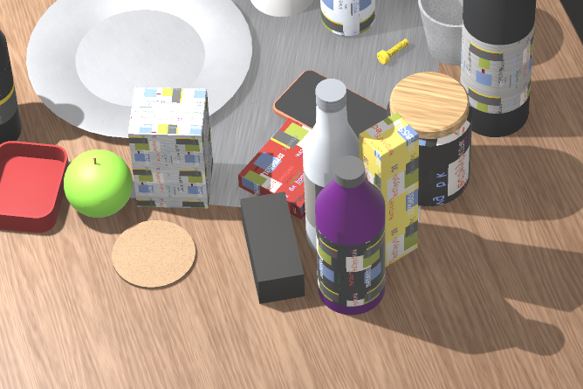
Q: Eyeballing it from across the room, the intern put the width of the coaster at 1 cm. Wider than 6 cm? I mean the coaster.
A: Yep.
